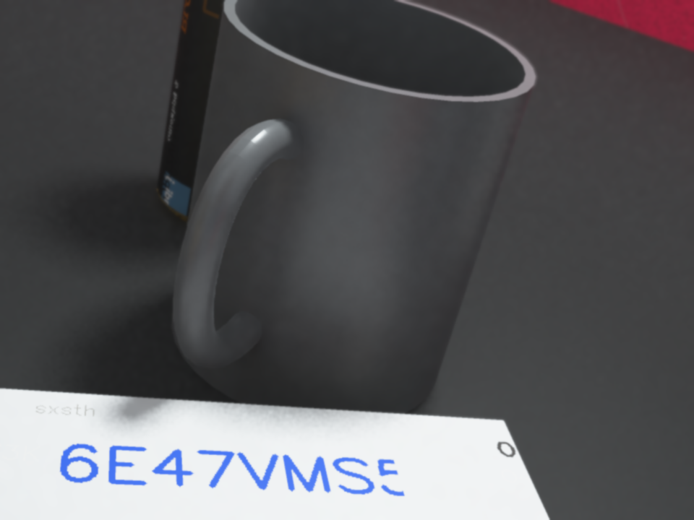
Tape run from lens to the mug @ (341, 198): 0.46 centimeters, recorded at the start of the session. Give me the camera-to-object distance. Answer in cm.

About 26 centimeters, going by the photo. Is 0.46 centimeters a typo?

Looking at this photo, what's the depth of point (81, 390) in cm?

28.6 centimeters

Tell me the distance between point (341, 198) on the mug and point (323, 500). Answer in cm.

7.6 centimeters

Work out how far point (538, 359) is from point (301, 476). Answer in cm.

14.1 centimeters

